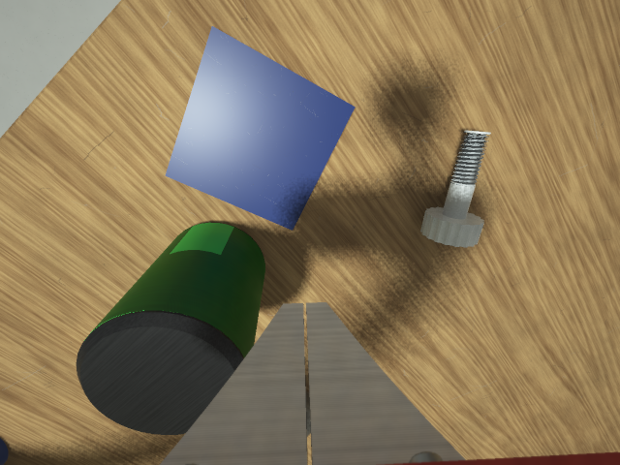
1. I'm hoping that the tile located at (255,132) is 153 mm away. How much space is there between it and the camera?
189 mm
